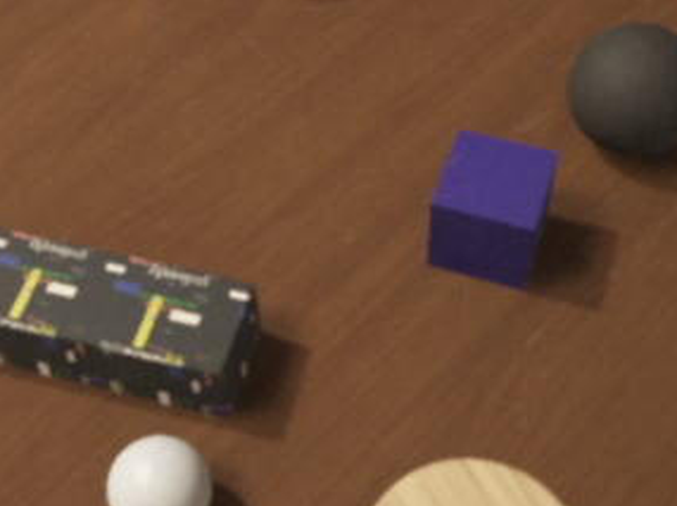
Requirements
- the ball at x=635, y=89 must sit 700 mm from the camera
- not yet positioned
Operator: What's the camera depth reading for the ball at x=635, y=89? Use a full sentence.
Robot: The camera is separated from the ball at x=635, y=89 by 600 mm.
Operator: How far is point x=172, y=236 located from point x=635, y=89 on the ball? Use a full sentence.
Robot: The distance from point x=635, y=89 on the ball to point x=172, y=236 is 236 mm.
